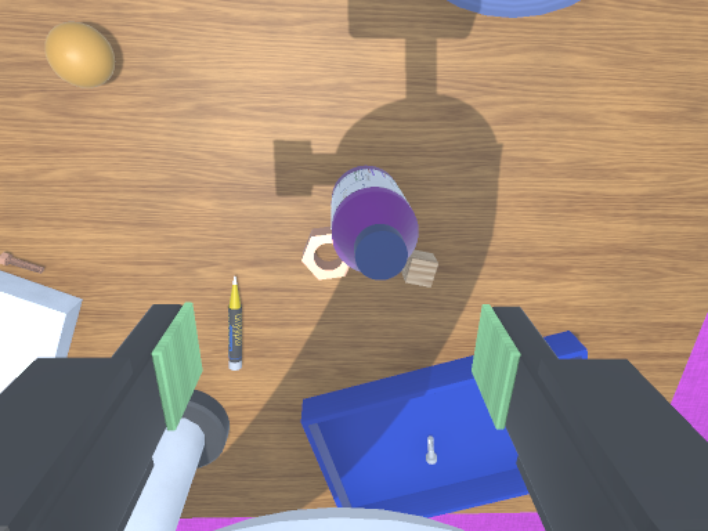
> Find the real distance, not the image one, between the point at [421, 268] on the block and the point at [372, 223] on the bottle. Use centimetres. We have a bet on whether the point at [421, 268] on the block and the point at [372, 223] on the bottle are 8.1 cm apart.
11.9 cm.
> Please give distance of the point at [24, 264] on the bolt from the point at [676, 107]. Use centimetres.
53.9 cm.
